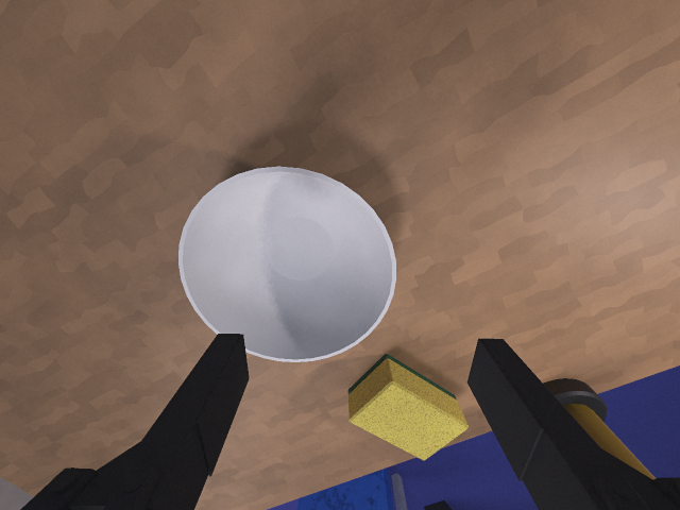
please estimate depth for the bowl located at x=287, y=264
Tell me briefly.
The camera is 0.257 m from the bowl located at x=287, y=264.
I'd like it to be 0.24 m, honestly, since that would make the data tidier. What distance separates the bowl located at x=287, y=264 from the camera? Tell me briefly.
That's 0.257 m.
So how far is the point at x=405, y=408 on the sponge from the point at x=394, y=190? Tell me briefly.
The distance is about 0.214 m.
